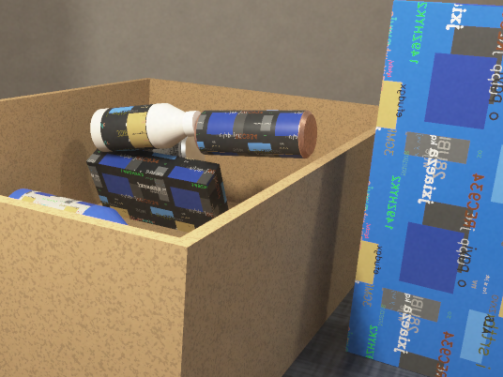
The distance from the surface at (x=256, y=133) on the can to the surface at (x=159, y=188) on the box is 15.5 cm.
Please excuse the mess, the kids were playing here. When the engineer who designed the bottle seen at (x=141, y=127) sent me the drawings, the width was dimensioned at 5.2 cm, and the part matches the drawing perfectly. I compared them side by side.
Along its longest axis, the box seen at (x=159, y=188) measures 17.7 cm.
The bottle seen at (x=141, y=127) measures 5.2 cm across.
